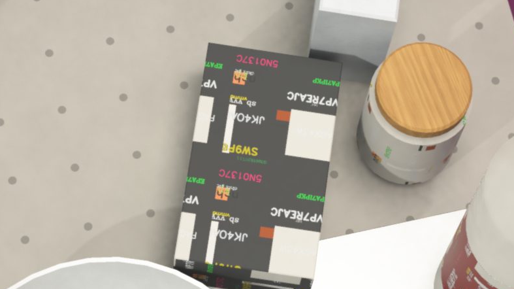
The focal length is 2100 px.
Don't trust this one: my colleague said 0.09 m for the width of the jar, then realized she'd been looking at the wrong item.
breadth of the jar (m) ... 0.07
